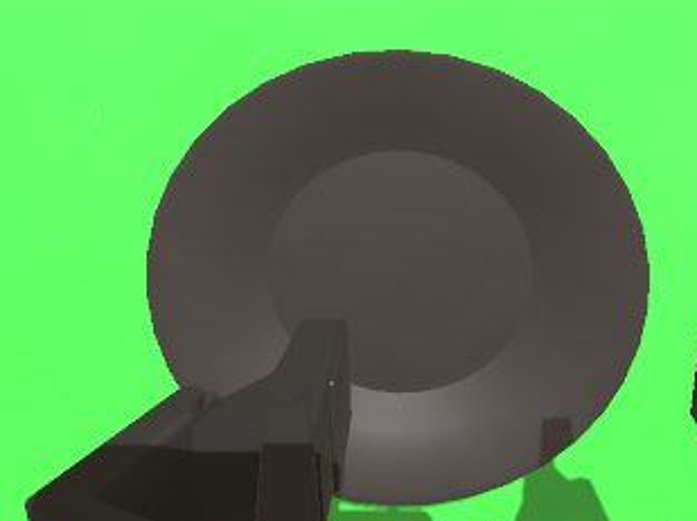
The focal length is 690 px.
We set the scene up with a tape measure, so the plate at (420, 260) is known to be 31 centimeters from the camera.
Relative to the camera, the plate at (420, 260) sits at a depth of 31 centimeters.
